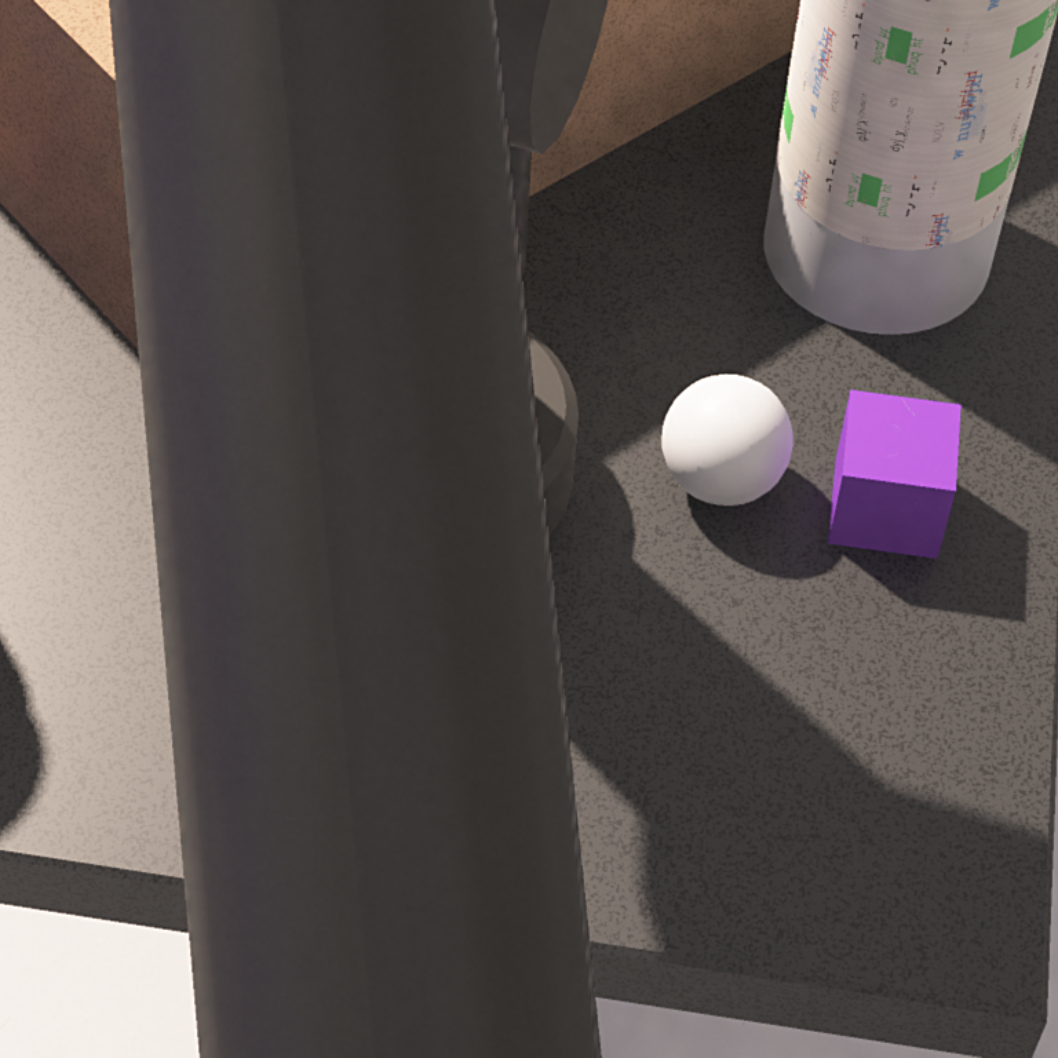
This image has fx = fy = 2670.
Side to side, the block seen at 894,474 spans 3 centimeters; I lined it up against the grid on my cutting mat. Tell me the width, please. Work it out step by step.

Physical size ≈ 3.0 cm, as given
There's nothing to calculate: the width is 3.0 cm.
